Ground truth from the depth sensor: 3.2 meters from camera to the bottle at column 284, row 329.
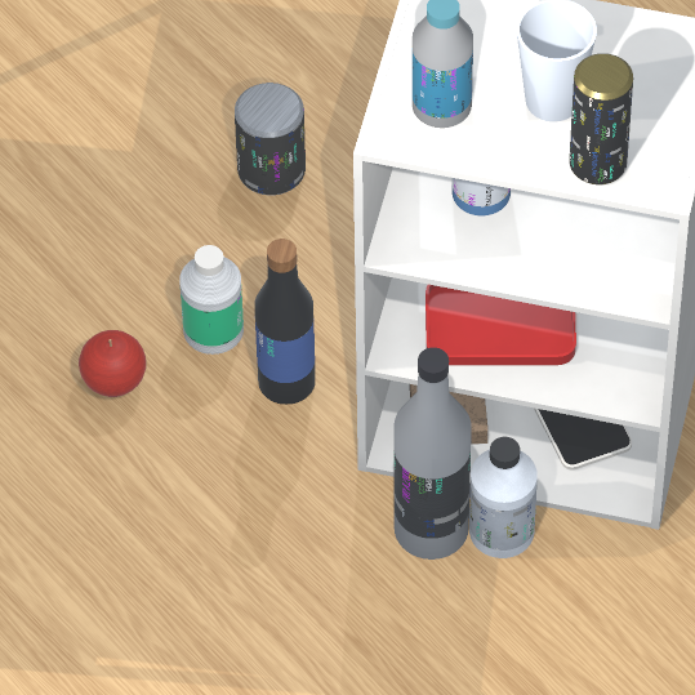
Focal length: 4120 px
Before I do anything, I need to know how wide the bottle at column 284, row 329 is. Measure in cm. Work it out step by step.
Distance from the camera = 320.0 cm (as stated)
Edge pixels: (255, 323), (313, 320)
Span in pixels = sqrt((313 - 255)**2 + (323 - 320)**2) = 58 px
Real span = distance from the camera * span in pixels / focal length = 320.0 * 58 / 4120 = 4.5 cm
